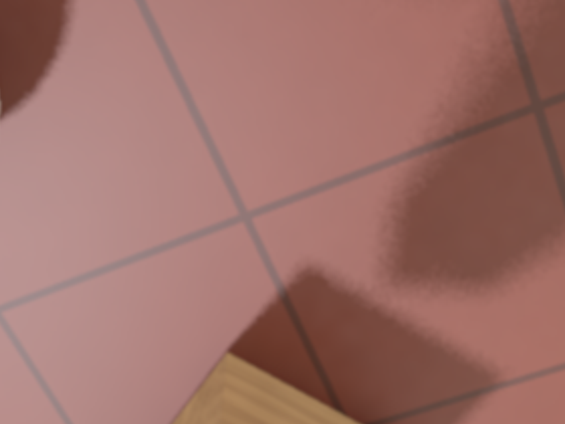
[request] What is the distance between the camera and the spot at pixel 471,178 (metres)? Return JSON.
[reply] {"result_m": 0.16}
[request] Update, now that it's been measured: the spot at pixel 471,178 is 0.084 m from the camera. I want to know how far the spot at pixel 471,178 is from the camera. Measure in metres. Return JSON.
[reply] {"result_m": 0.084}
